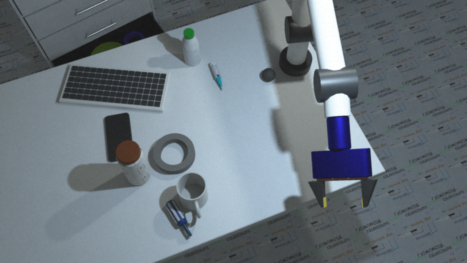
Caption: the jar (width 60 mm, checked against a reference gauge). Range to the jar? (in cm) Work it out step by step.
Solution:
Actual size = 6.0 cm, as given
Opposite edges: (121, 168), (144, 157)
Size in the image = √((144 - 121)² + (168 - 157)²) = 25 px
Focal length ≈ 470 px
Distance from the camera = focal length · actual size / size in the image = 470 · 6.0 / 25 = 112.8 cm
